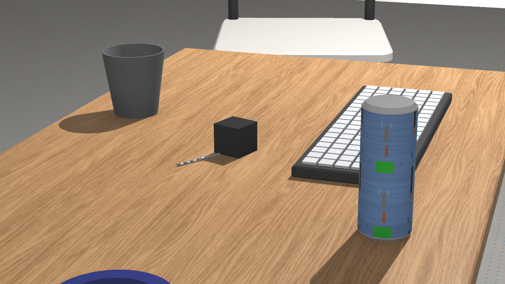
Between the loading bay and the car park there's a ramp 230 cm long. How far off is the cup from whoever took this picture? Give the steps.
Actual span ≈ 7.1 cm
Opposite edges: (107, 81), (161, 81)
Apparent span = 161 - 107 = 54 px
Focal length ≈ 970 px
Depth = focal length * actual span / apparent span = 970 * 7.1 / 54 = 127.5 cm
